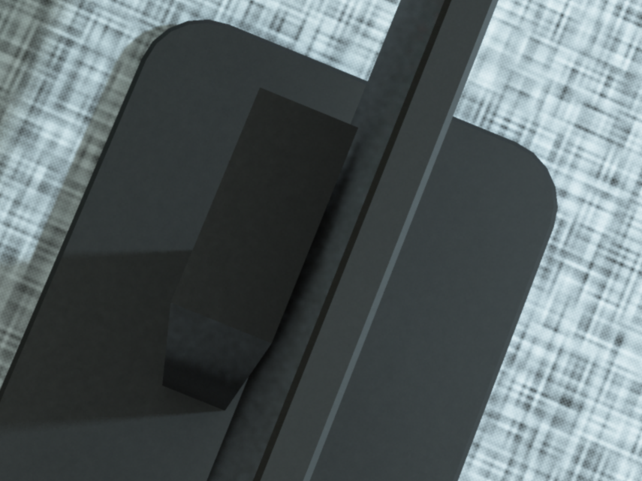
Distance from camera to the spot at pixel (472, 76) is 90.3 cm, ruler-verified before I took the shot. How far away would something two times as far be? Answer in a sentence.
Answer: Going by the figure you gave, it's 180.6 cm.
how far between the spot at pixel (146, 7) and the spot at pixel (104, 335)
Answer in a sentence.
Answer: I get 15.7 cm.
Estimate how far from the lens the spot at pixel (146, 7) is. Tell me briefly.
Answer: 89.4 cm.
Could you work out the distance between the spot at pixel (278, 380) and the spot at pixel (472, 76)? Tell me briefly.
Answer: Straight line: 49.6 cm.
